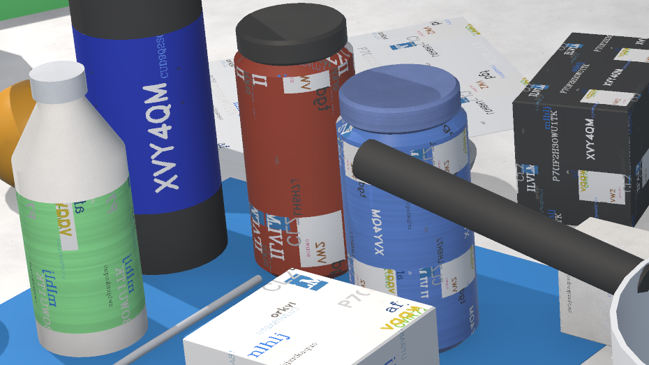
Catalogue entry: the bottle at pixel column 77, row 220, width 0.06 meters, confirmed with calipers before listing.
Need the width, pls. 0.06 meters
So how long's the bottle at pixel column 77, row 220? Approximately 0.16 meters
